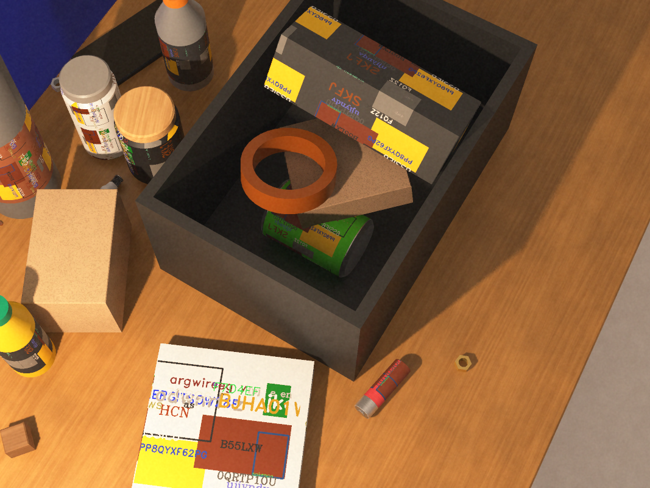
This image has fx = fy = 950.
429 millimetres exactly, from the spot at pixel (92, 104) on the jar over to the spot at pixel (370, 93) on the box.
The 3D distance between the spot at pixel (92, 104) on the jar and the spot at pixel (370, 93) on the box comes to 429 millimetres.
